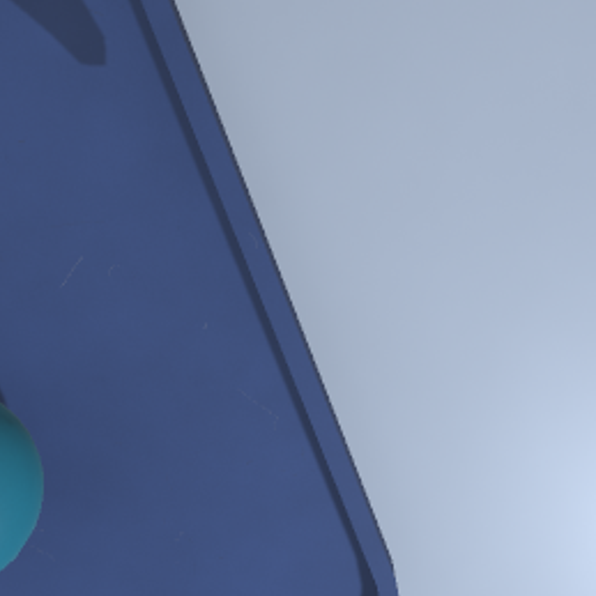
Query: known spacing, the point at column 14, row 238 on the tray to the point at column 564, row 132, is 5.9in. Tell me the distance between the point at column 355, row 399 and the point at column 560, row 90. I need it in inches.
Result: 3.9in
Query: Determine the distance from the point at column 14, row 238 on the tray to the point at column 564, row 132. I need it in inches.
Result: 5.9in
